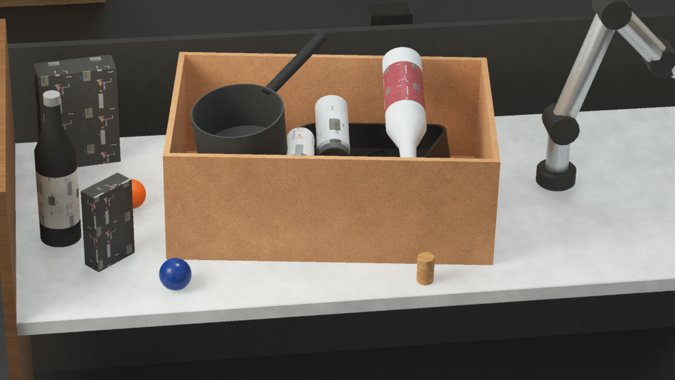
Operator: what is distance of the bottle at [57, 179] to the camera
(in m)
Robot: Approx. 3.49m
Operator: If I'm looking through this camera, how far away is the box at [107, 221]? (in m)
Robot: Approx. 3.47m
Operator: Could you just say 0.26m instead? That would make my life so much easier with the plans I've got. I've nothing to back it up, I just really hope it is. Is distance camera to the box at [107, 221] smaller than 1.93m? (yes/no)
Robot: No
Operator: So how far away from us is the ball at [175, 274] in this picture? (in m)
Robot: Approx. 3.42m
